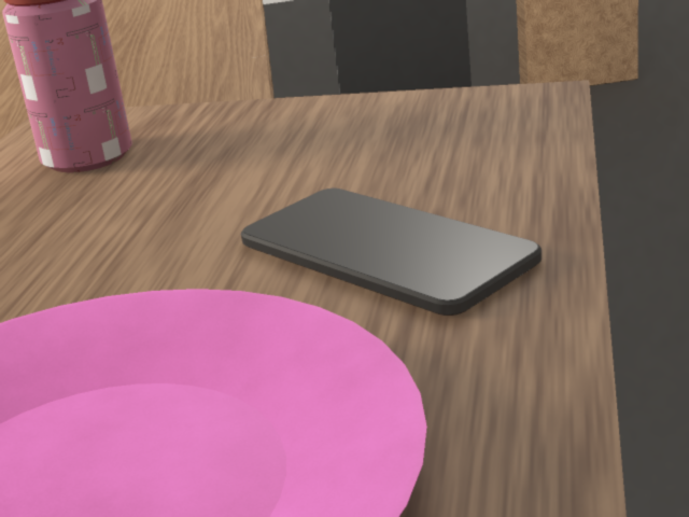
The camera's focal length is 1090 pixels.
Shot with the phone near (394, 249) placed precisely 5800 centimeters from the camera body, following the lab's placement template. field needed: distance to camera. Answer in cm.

That 5800 centimeters doesn't fit this picture. I'd estimate 56.3 centimeters.

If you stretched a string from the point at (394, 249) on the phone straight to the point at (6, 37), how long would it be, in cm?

75.1 centimeters

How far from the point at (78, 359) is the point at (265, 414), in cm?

10.1 centimeters

